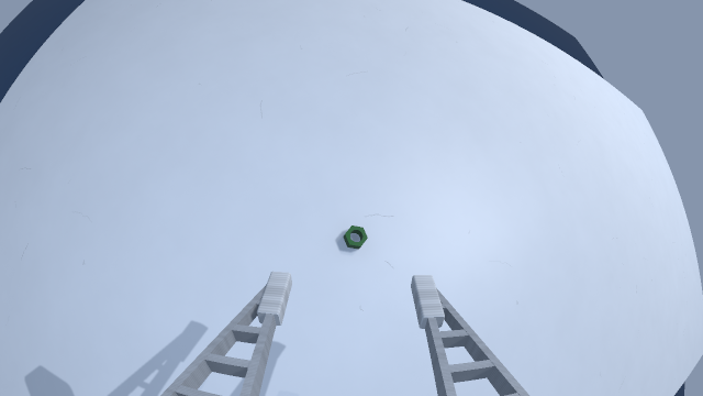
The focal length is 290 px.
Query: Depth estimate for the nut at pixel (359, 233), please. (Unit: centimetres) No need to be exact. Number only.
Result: 23
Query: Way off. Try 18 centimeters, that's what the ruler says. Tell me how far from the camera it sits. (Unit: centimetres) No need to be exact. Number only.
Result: 18
